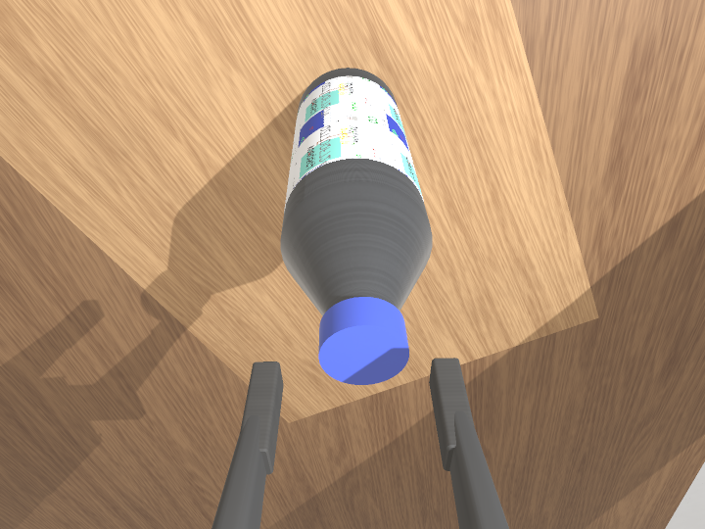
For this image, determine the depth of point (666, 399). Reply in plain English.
Maybe 519 millimetres.

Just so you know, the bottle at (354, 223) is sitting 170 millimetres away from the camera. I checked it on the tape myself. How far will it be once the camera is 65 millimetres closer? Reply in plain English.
That comes to 105 millimetres.

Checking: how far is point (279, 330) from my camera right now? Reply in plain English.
Depth: 408 millimetres.

